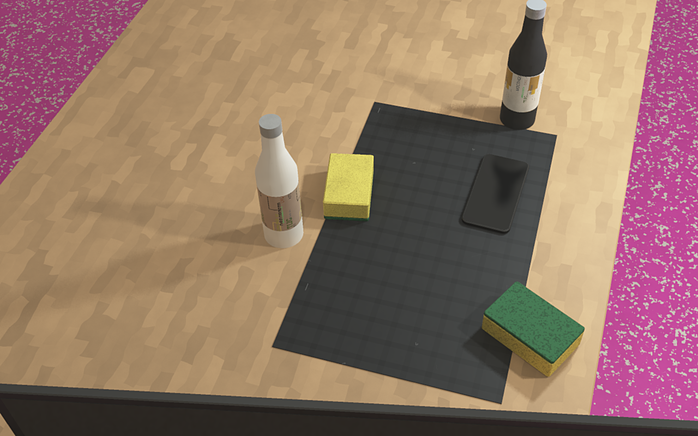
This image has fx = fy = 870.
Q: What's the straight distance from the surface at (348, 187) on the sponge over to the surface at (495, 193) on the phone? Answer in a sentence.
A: The segment joining the surface at (348, 187) on the sponge and the surface at (495, 193) on the phone has a length of 23.2 cm.
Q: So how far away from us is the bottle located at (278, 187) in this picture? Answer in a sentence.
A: The z-distance from the camera to the bottle located at (278, 187) is 120.5 cm.
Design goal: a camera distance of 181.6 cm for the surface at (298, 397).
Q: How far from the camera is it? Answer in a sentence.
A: In camera coordinates, the surface at (298, 397) has a depth of 114 cm.
